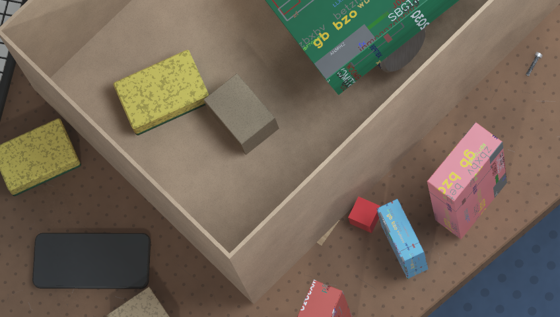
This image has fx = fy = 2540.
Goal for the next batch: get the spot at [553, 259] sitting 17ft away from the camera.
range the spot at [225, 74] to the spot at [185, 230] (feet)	0.8
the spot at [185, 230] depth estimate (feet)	10
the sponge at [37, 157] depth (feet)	10.3
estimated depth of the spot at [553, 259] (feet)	12.6
